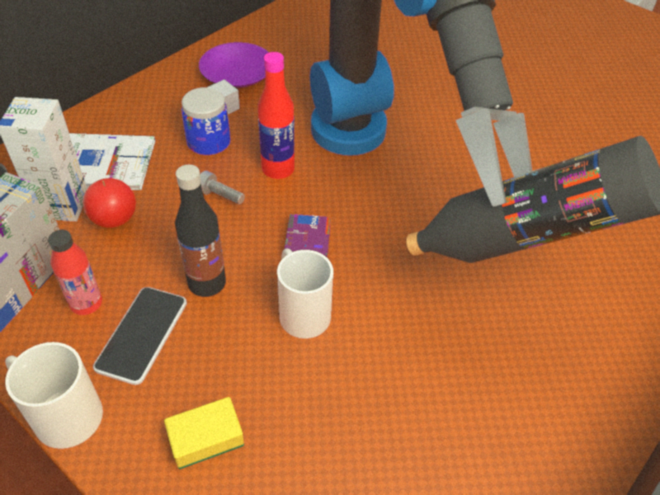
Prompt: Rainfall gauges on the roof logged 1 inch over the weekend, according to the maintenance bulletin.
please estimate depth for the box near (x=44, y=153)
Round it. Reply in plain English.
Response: Maybe 40 inches.

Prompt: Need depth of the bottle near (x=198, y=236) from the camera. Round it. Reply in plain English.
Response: That's 37 inches.

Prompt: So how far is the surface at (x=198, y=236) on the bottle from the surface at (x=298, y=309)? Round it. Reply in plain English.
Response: About 7 inches, straight-line.

